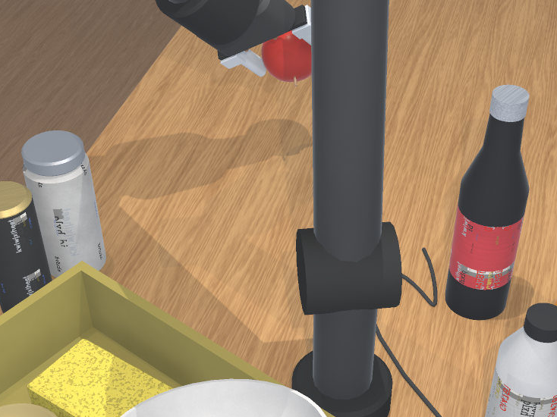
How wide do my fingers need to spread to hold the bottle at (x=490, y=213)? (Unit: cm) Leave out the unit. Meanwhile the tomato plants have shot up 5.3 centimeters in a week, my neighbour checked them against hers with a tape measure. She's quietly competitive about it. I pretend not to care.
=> 5.8
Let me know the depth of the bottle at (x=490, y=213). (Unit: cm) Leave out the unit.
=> 84.3
